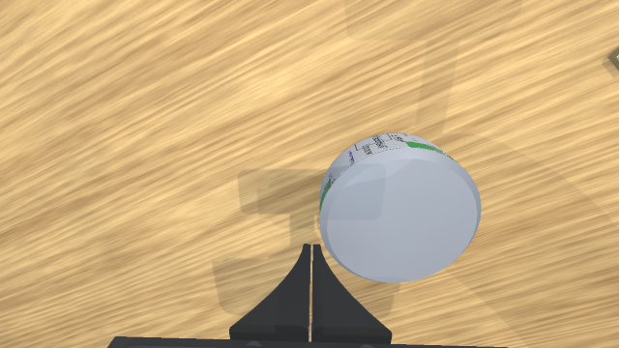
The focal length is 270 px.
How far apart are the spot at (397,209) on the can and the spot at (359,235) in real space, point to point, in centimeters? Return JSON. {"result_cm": 2.4}
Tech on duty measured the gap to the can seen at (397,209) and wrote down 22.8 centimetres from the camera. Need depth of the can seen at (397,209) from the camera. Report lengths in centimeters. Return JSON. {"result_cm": 22.8}
